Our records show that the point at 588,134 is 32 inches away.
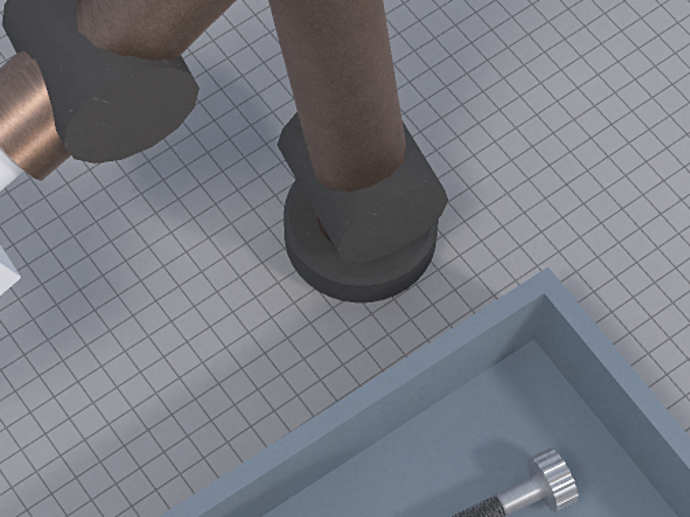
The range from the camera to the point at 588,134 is 32 inches.
